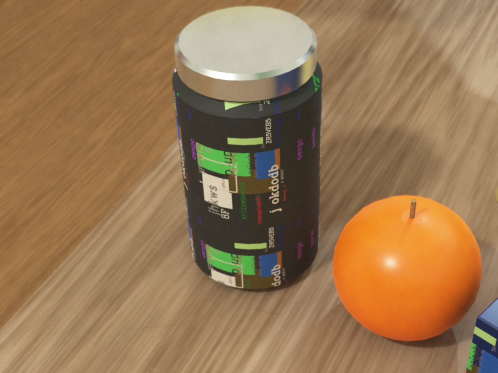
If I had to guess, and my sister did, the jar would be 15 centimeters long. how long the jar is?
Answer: 14.5 centimeters, roughly.
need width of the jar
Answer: Just about 6.9 centimeters.
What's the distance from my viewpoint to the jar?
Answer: Looks like 38.8 centimeters.
